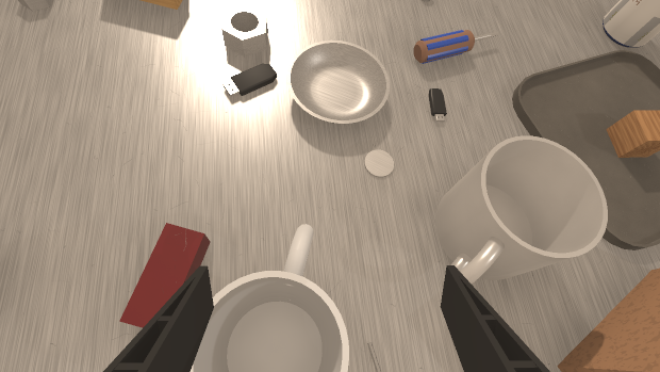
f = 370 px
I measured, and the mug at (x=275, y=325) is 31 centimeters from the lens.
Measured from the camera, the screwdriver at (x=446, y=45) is 44 centimeters away.
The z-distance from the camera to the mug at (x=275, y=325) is 31 centimeters.
